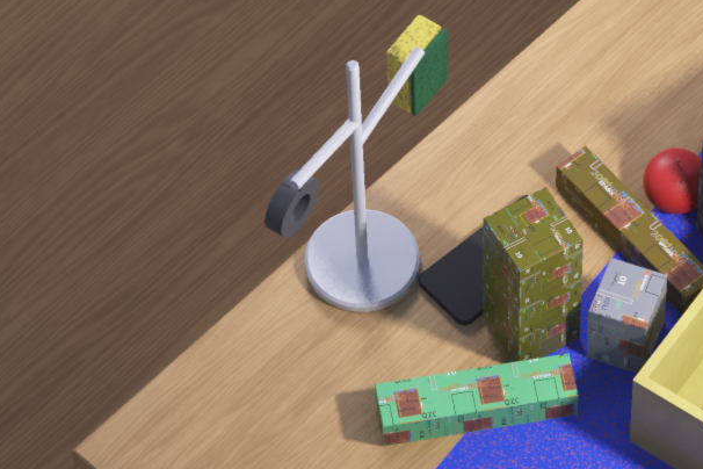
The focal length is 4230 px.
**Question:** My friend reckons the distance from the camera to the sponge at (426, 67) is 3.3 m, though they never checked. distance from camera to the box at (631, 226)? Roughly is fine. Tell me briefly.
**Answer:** Roughly 4.1 m from the viewpoint.

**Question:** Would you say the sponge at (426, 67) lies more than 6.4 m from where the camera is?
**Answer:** no

